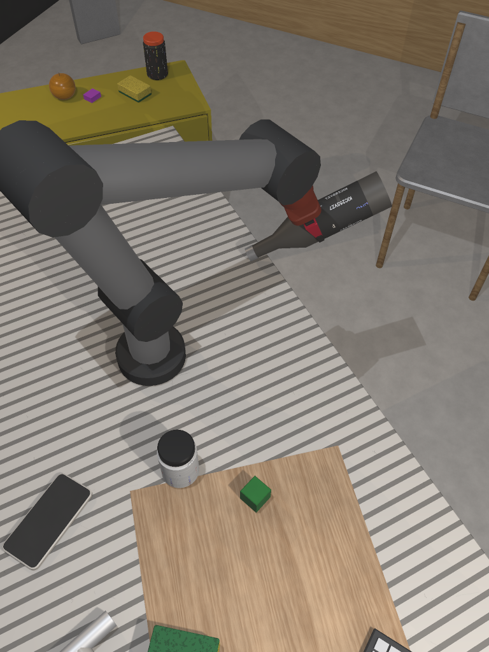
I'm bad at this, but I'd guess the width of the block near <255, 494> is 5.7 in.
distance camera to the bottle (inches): 47.3
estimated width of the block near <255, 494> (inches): 1.6
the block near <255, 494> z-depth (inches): 38
